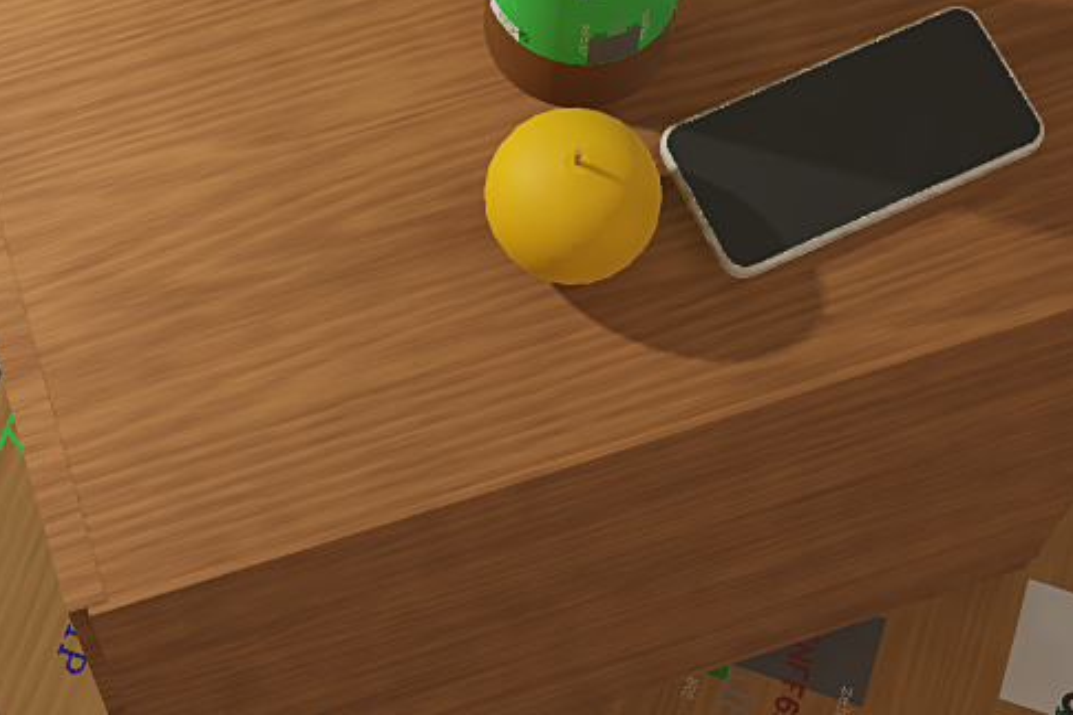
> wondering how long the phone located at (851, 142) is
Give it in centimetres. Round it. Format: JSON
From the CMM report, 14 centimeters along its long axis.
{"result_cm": 14}
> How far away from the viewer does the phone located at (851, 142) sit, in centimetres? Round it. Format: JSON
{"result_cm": 113}
